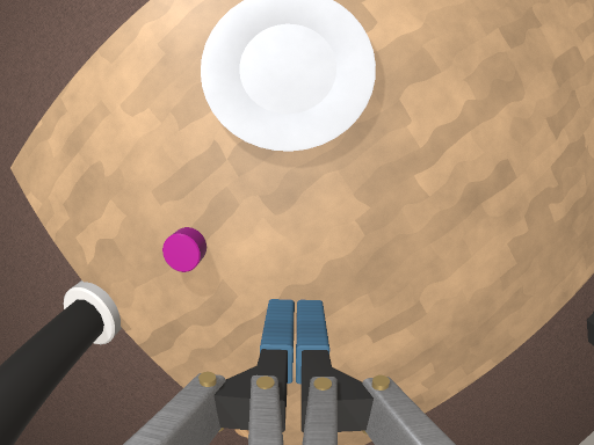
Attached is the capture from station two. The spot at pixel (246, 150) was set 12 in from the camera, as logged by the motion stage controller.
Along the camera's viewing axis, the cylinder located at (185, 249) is 11.8 in out.
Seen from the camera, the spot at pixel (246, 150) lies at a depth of 12 in.
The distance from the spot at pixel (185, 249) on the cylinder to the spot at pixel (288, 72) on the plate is 8.1 in.
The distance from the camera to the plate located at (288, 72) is 11.1 in.
